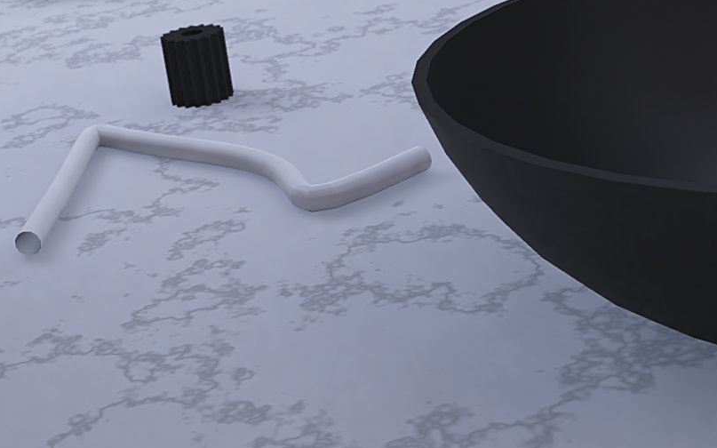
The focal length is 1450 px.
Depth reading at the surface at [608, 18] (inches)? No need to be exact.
It's roughly 14 inches from the lens.
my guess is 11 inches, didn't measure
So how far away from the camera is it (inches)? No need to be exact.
Maybe 14 inches.
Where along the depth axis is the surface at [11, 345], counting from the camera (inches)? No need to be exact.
It's about 13 inches away.
